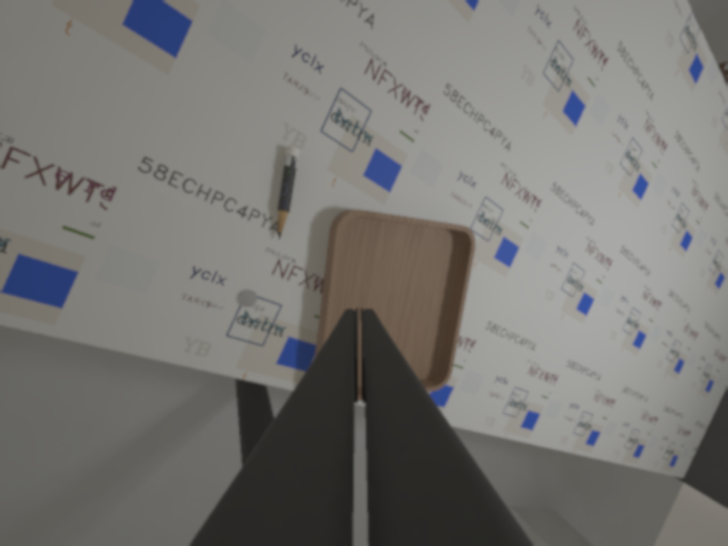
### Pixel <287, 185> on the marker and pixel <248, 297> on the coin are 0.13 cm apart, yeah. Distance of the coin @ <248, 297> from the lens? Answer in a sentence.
It's roughly 0.349 meters from the lens.

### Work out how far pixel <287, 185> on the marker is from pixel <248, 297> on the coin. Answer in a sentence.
I think there's been a mix-up: it looks like 0.13 meters, not 0.13 cm.

